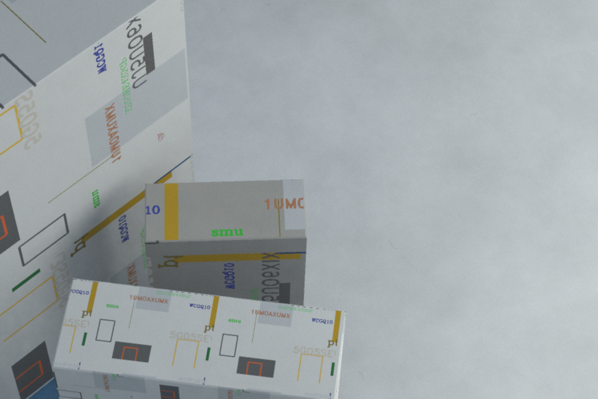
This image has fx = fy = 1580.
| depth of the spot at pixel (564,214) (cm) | 116.8 |
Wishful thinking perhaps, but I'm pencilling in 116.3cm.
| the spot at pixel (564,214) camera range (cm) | 116.8 |
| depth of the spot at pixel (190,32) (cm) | 125.3 |
